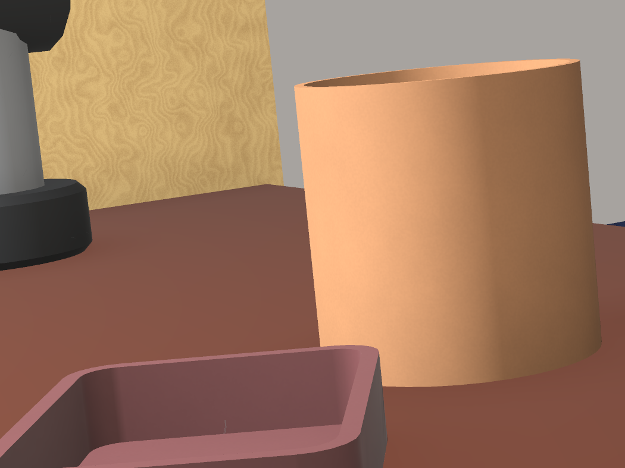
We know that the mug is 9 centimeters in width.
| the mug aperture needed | 9 centimeters |
